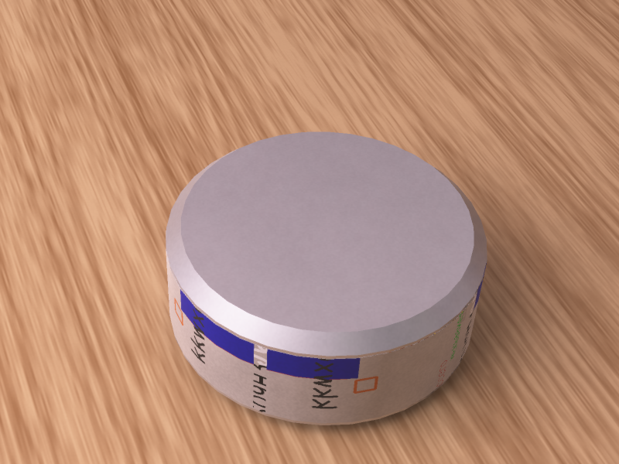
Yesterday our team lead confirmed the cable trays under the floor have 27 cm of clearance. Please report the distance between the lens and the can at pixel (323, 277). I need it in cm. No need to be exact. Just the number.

28

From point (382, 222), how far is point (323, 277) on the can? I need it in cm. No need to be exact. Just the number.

3

